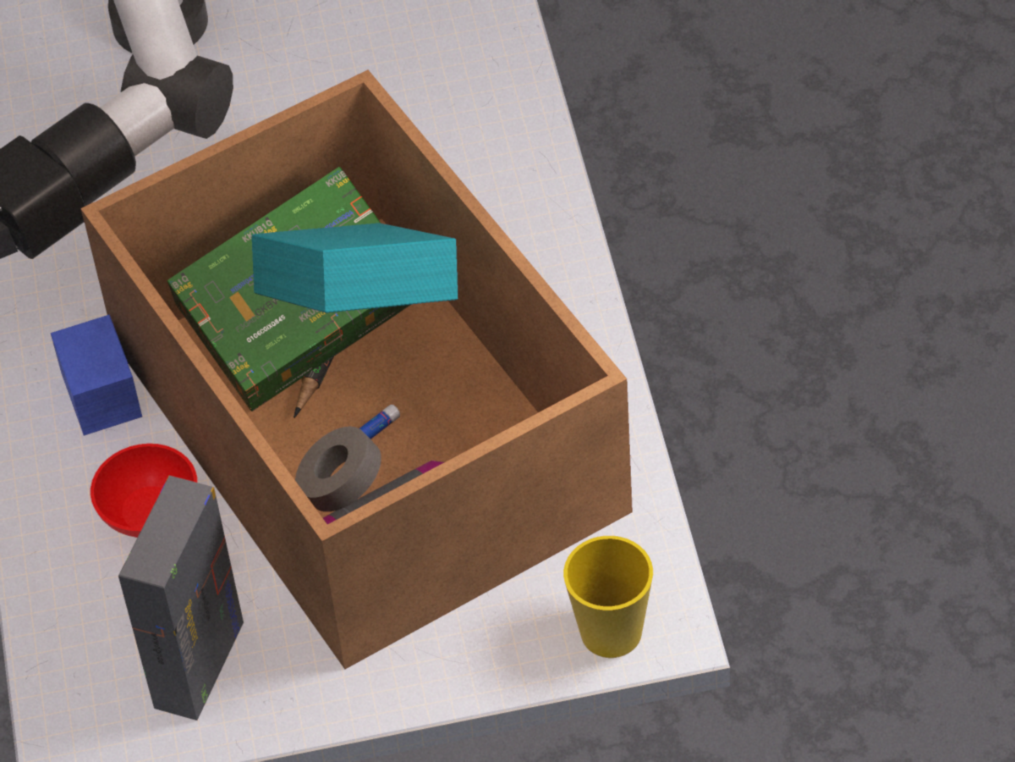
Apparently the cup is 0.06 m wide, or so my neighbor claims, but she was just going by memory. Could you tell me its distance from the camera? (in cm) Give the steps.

Real span ~ 5.9 cm
Endpoints: (568, 596), (649, 596)
Span in the image = 649 - 568 = 81 px
Focal length ~ 3130 px
Depth = focal length * real span / span in the image = 3130 * 5.9 / 81 = 228.0 cm
